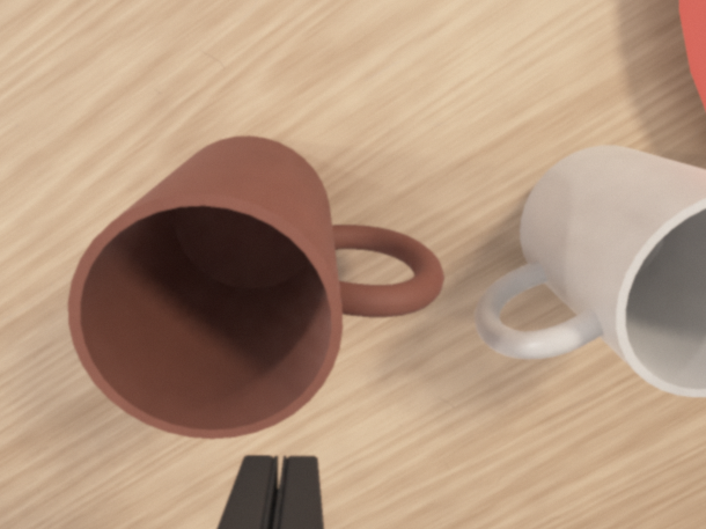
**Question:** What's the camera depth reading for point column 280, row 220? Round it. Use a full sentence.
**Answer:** The distance between the lens and point column 280, row 220 is 14 centimetres.

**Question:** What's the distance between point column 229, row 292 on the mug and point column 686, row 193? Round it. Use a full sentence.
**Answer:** The 3D distance between point column 229, row 292 on the mug and point column 686, row 193 comes to 18 centimetres.

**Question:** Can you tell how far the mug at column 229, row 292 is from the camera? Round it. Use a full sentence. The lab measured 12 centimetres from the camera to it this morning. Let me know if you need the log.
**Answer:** Along the camera's viewing axis, the mug at column 229, row 292 is 12 centimetres out.

